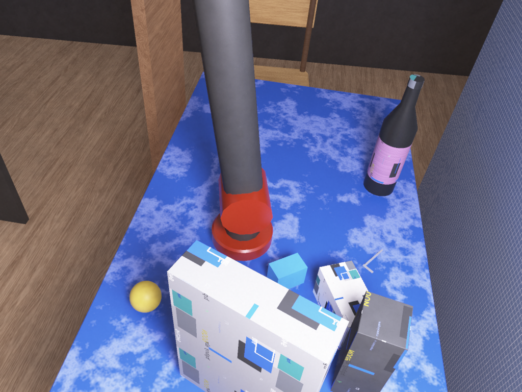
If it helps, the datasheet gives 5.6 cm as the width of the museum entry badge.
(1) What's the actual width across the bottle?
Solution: 7.4 cm.
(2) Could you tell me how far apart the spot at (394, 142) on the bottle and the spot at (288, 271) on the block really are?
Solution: 37.6 cm.
